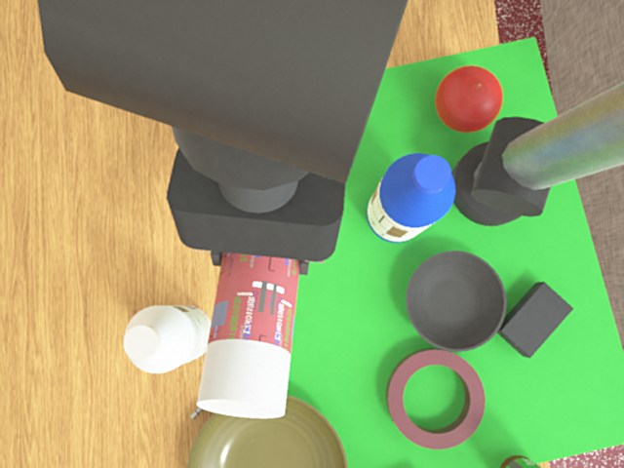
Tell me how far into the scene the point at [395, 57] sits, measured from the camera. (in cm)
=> 73.3 centimetres
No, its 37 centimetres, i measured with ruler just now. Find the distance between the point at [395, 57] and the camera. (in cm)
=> 37 centimetres
